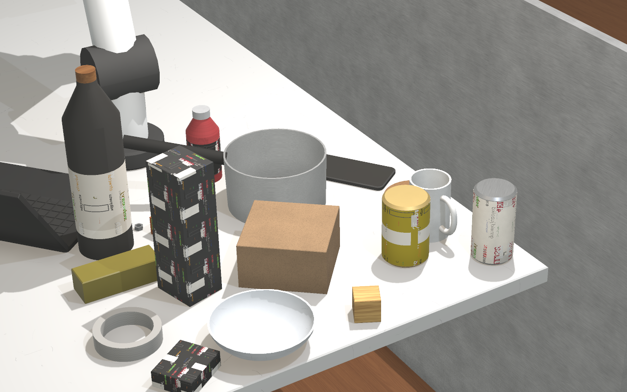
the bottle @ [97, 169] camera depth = 2.01 m
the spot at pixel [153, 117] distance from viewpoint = 2.51 m
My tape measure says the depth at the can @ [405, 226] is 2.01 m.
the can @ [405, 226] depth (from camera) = 2.01 m
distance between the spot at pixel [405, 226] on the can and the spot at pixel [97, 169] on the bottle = 0.47 m
